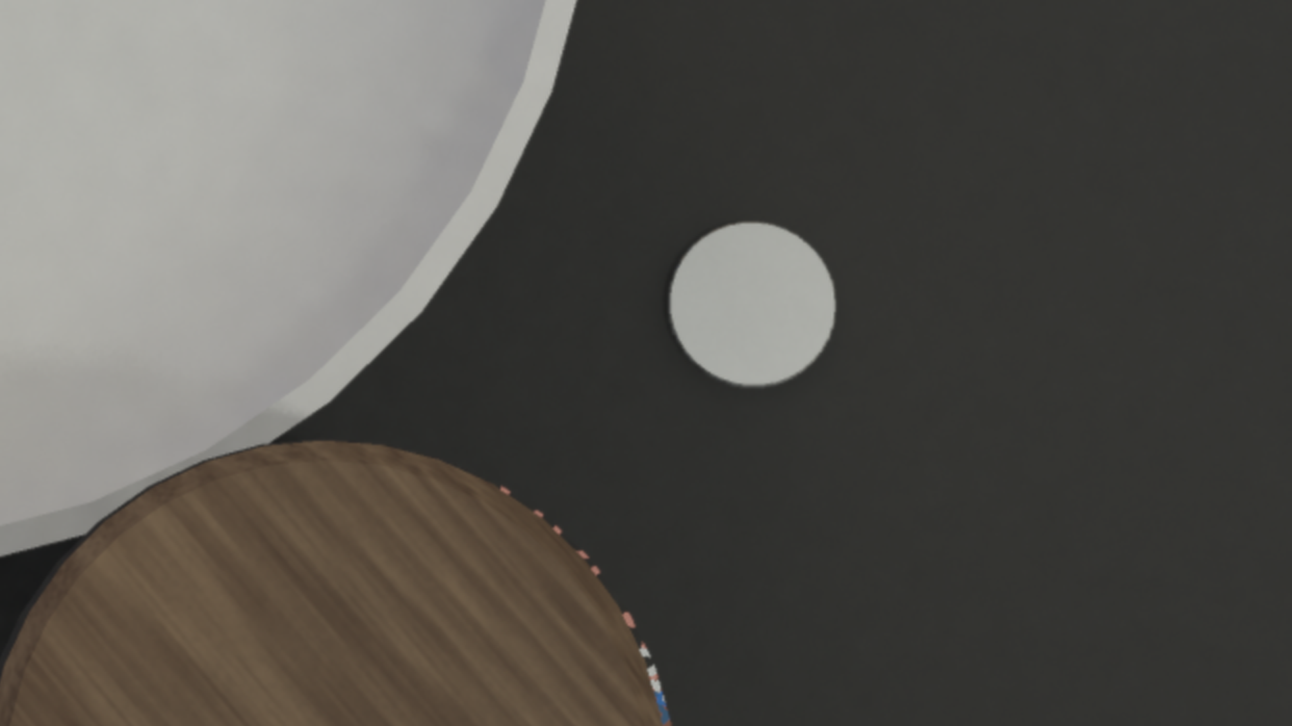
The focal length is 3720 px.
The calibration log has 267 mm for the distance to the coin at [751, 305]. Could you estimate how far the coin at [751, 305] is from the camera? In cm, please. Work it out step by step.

Depth: about 26.7 cm, as given
No estimate is needed, so the answer is 26.7 cm.
